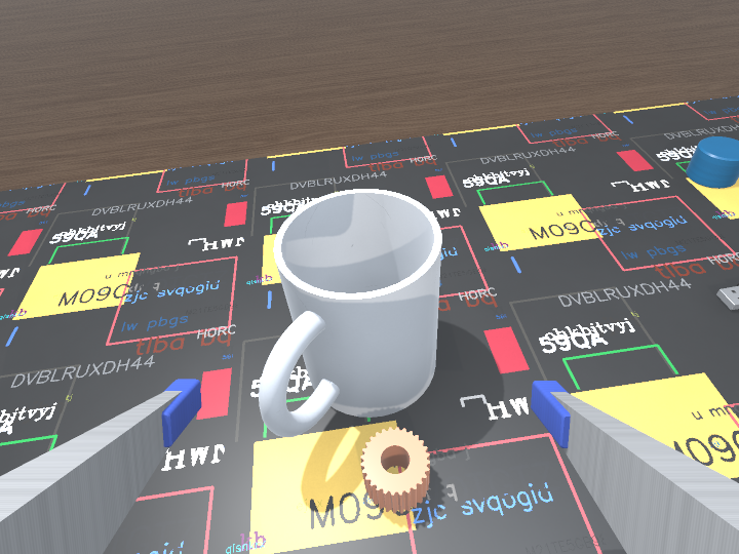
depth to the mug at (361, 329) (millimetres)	180
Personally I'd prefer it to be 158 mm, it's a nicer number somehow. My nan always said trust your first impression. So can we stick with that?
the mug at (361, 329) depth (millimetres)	180
